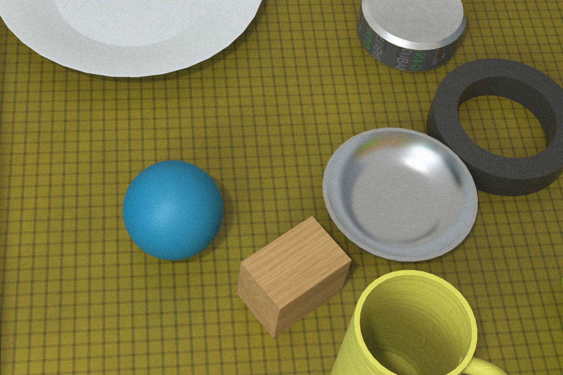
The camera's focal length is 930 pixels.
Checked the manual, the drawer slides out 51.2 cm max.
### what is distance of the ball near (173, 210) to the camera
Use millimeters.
Around 584 mm

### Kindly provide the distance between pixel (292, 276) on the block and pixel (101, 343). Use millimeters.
Around 132 mm

